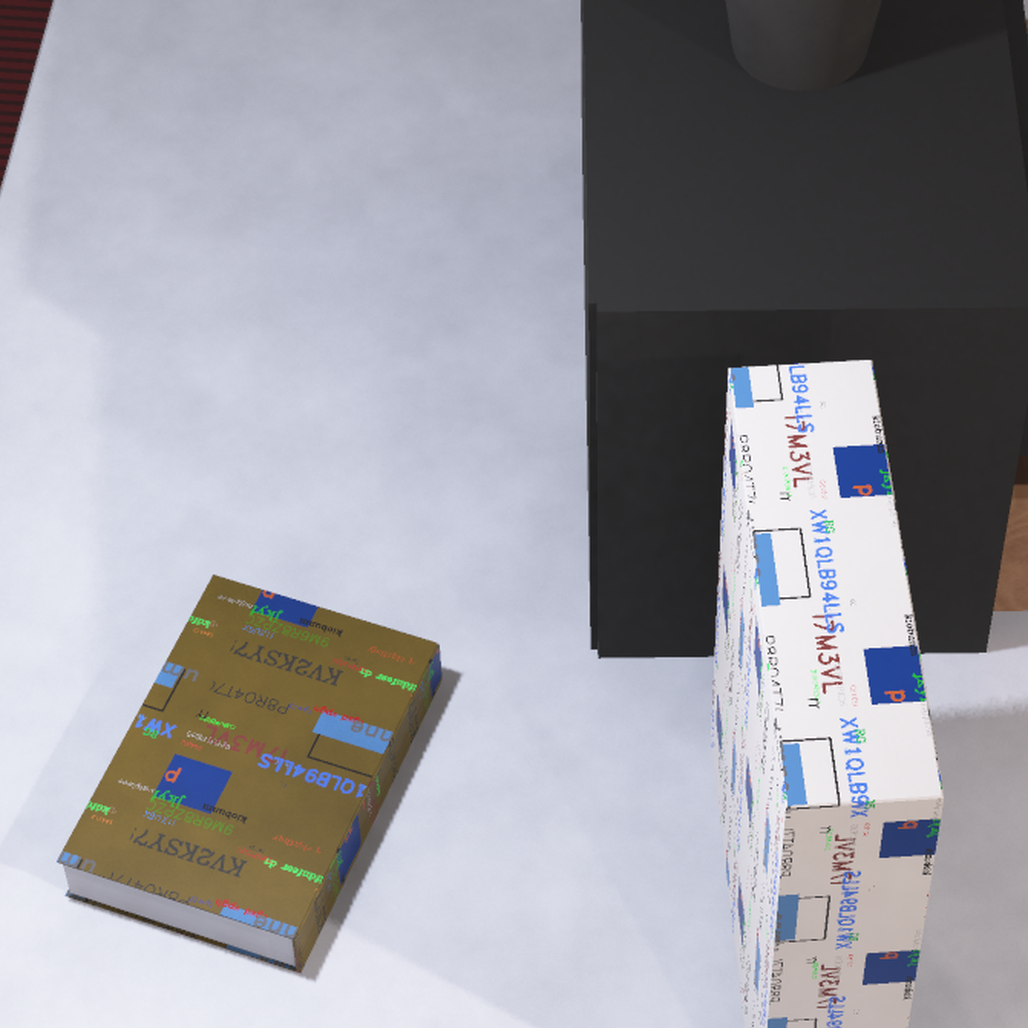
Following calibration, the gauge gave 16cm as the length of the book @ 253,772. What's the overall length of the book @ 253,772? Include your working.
Physical size ≈ 16.0 cm (as stated)
So the length is 16.0 cm.
